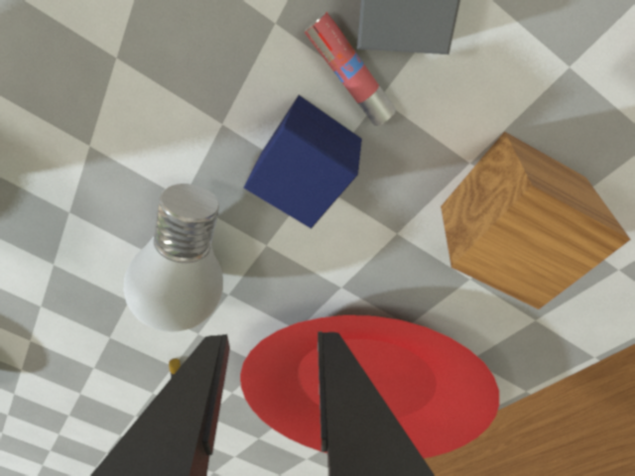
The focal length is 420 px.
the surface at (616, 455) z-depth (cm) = 188.3
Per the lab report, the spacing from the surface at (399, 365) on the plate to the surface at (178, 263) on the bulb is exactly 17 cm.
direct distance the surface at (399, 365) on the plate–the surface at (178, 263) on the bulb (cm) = 17
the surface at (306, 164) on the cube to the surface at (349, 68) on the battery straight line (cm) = 4.2
